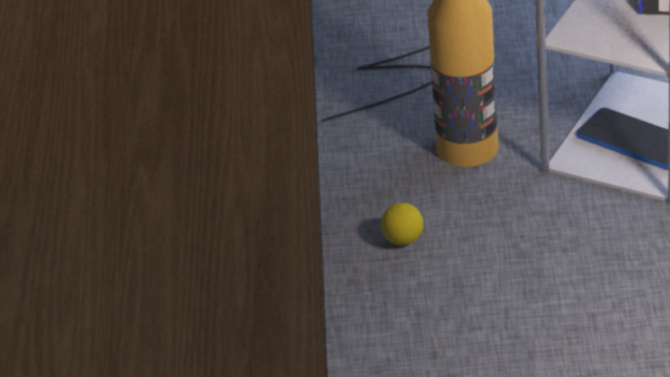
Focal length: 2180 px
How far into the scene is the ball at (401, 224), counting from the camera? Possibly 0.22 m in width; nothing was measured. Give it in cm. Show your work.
Real size ≈ 5.5 cm
Edges: (381, 224), (423, 224)
Size in pixels = 423 - 381 = 42 px
Distance = focal length × real size / size in pixels = 2180 × 5.5 / 42 = 285.5 cm
